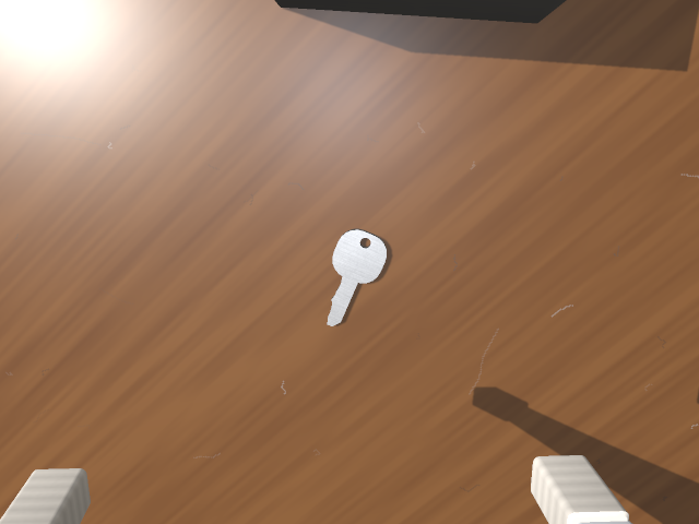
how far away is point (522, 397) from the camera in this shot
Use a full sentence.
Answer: Measured from the camera, point (522, 397) is 9.8 inches away.
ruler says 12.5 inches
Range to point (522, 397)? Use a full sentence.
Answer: The range from the camera to point (522, 397) is 12.5 inches.
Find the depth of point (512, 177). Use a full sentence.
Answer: The depth of point (512, 177) is 11.7 inches.
